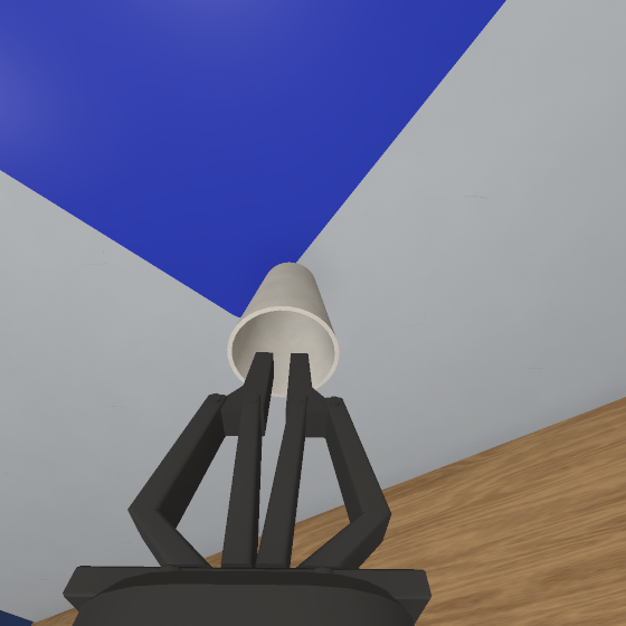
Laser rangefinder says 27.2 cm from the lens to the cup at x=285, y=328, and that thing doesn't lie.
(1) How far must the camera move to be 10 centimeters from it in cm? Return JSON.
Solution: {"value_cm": 17.2}
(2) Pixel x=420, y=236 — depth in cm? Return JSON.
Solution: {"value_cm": 27.1}
